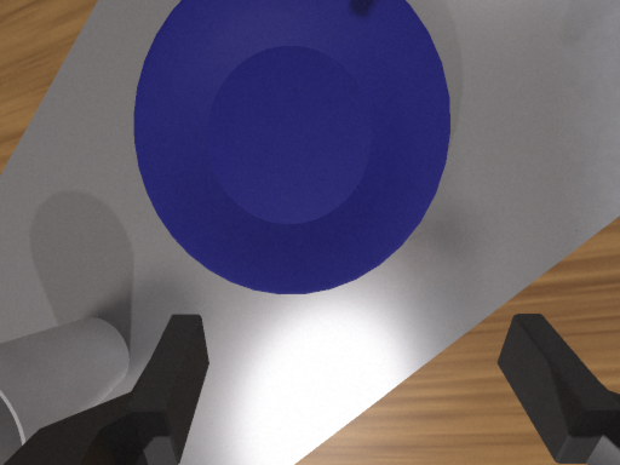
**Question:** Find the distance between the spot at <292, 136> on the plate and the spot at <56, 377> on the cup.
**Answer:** 204 mm

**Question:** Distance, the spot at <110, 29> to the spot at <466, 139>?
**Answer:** 235 mm

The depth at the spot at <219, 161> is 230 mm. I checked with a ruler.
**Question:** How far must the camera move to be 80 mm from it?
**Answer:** 150 mm

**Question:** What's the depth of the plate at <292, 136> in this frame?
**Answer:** 215 mm

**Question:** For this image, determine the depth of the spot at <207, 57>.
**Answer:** 214 mm

